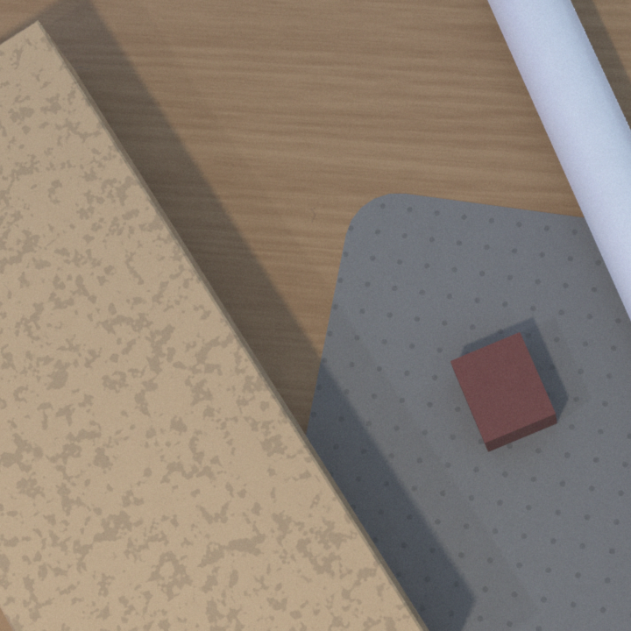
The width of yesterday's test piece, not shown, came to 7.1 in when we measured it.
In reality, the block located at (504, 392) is 0.9 in wide.
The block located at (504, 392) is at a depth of 21.5 in.
